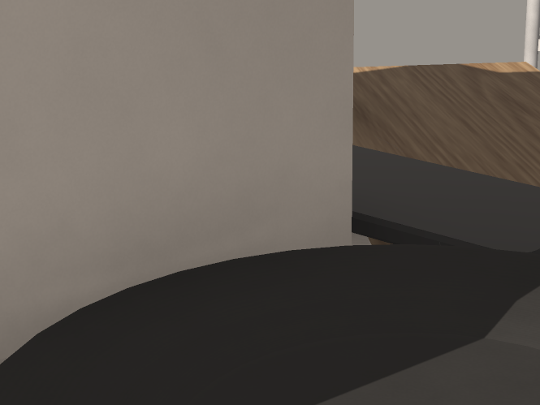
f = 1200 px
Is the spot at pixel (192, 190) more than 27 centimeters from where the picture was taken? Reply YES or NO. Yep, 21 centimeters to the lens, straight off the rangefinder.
NO

